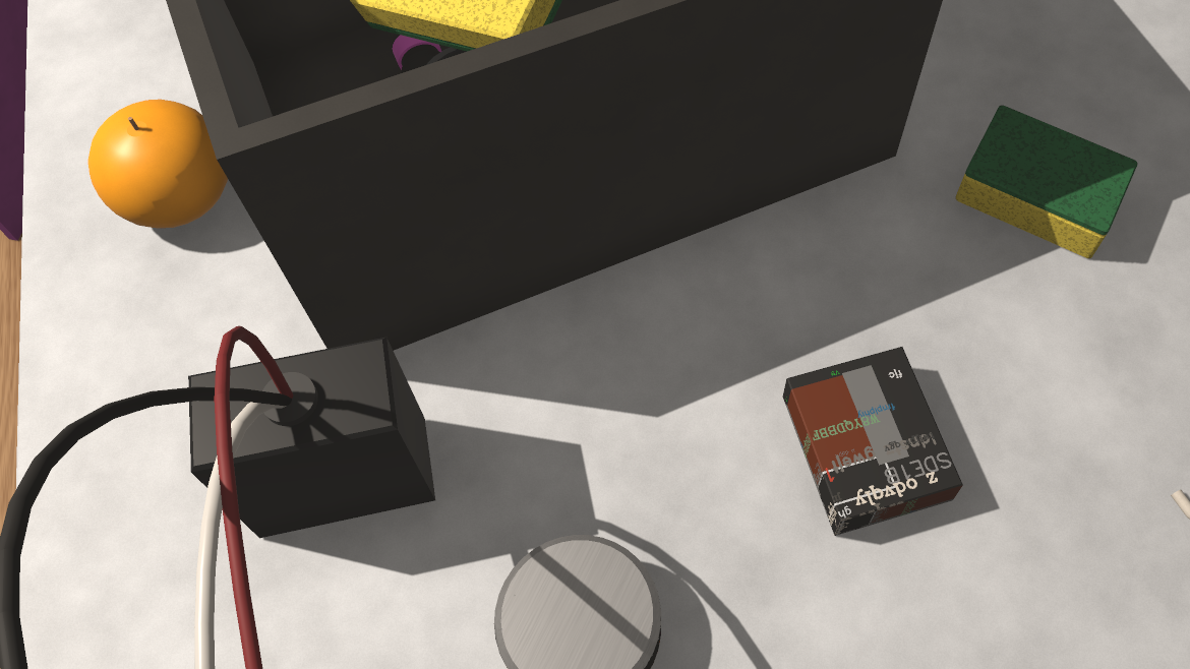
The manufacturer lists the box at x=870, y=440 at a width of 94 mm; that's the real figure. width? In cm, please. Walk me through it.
Actual size ≈ 9.4 cm, as given
Answer: 9.4 cm
